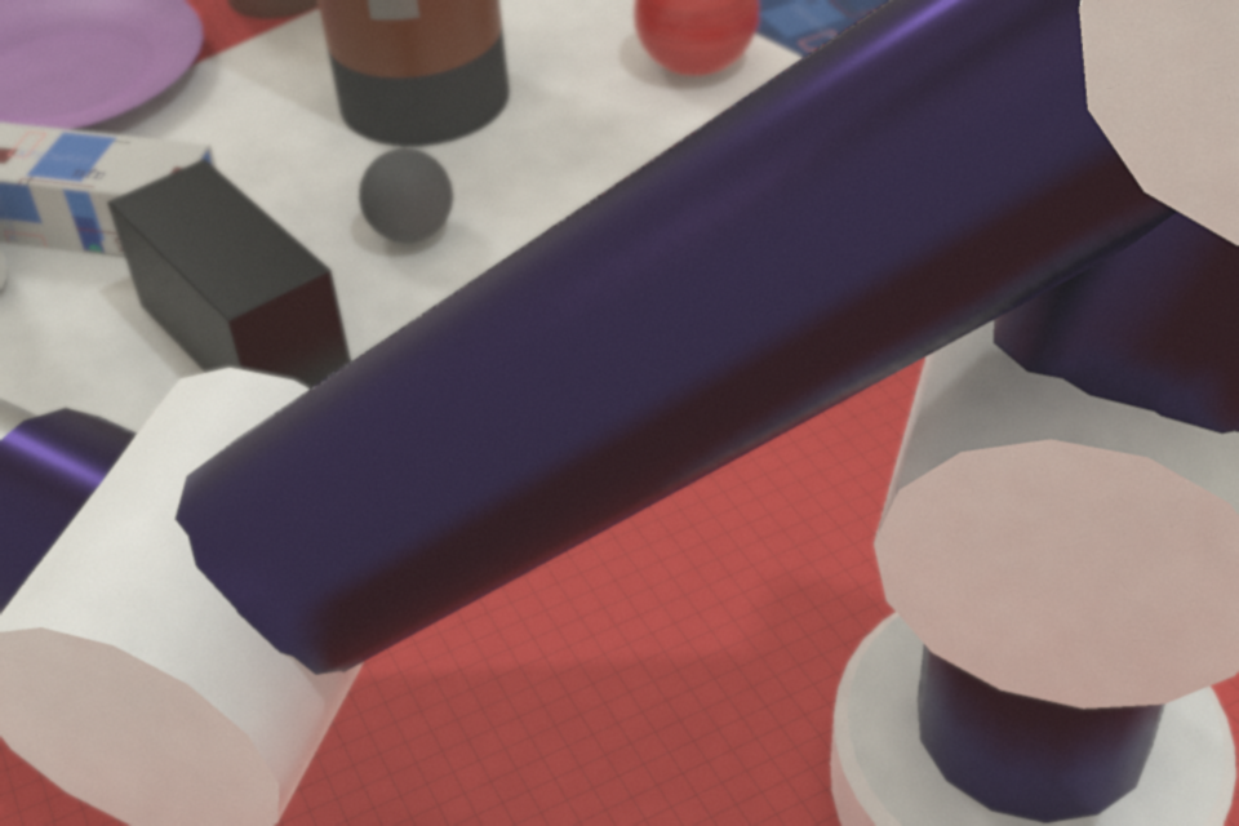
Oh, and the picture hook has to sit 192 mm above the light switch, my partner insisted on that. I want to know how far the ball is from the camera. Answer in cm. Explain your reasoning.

Real size ≈ 4.1 cm
Endpoints: (359, 195), (452, 195)
Size in pixels = 452 - 359 = 93 px
Focal length ≈ 1630 px
Distance = focal length × real size / size in pixels = 1630 × 4.1 / 93 = 71.9 cm
